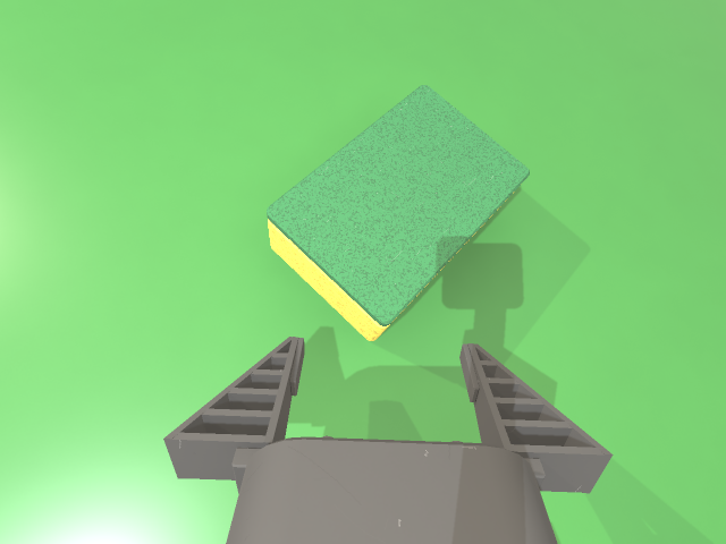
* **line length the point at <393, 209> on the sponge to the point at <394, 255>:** 0.9 inches
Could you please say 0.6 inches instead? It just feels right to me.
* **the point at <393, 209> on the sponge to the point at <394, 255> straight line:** 0.9 inches
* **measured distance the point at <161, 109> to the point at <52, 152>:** 2.3 inches
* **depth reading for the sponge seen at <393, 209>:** 7.4 inches
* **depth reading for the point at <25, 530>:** 6.3 inches
